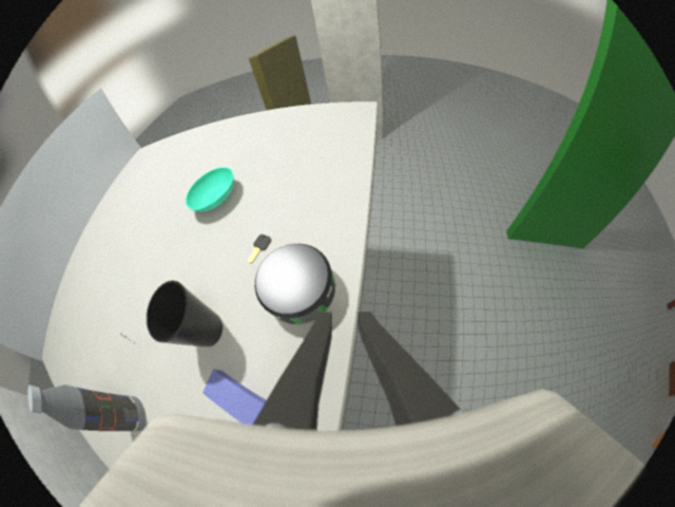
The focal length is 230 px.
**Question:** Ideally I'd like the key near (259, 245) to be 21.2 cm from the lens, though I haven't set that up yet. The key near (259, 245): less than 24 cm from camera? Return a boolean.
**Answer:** False

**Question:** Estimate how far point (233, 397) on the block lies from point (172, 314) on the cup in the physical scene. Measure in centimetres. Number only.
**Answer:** 11.8

